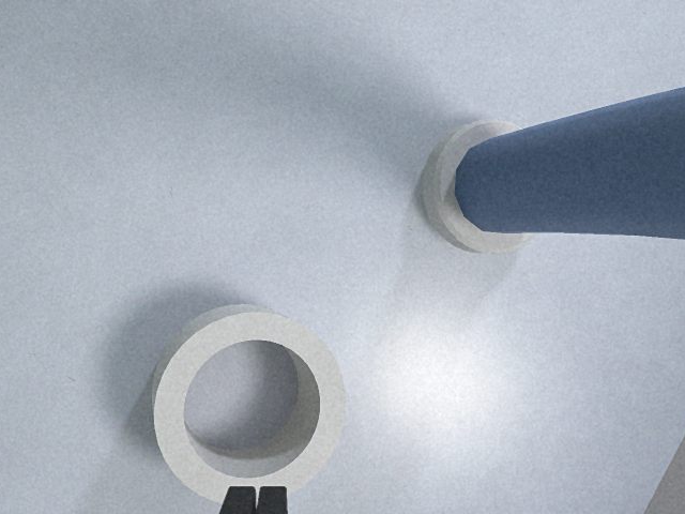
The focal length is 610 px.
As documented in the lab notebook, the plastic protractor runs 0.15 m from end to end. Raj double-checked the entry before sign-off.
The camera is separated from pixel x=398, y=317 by 0.414 m.
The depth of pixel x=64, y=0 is 0.344 m.
